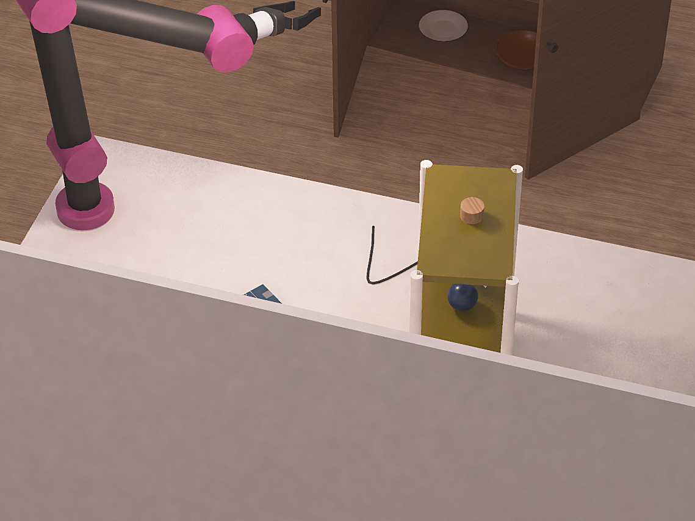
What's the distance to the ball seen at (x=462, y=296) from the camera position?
3.45 metres.
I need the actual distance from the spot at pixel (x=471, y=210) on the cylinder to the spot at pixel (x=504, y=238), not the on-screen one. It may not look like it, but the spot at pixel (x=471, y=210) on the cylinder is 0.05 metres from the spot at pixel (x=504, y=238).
0.05 metres.
